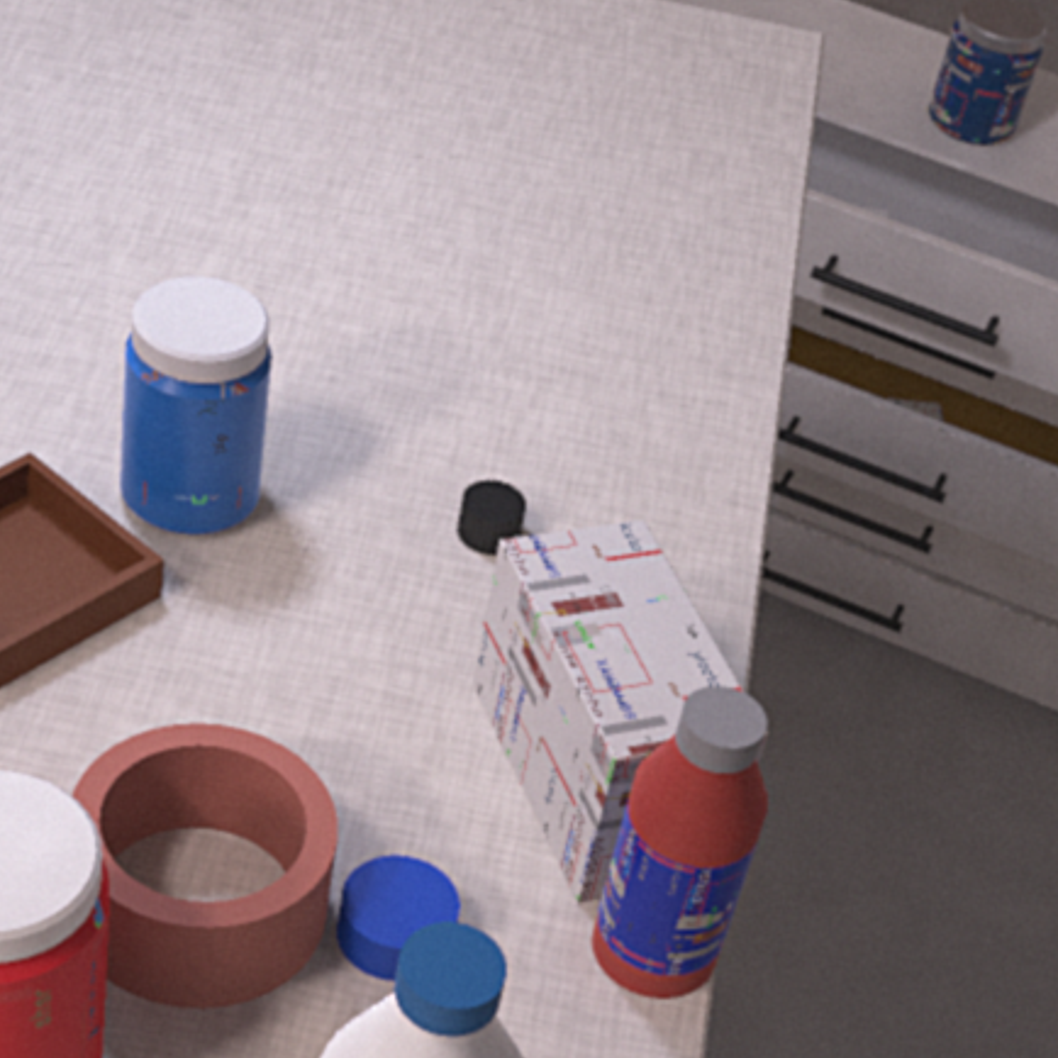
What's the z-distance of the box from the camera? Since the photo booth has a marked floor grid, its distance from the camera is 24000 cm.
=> About 91 cm, going by the photo. Is 24000 cm a typo?
